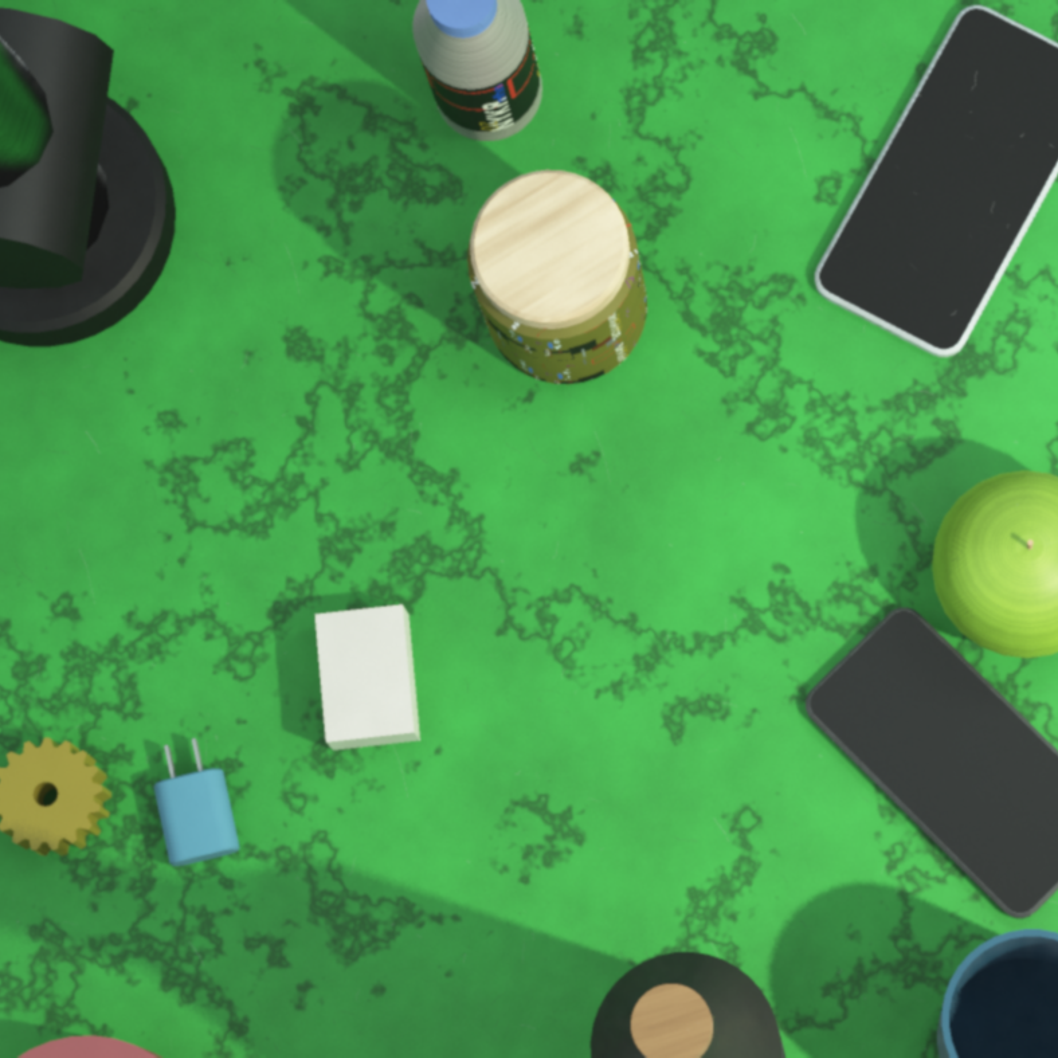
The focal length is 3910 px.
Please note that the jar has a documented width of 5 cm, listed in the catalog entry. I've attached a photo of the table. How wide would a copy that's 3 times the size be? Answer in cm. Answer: 15 cm
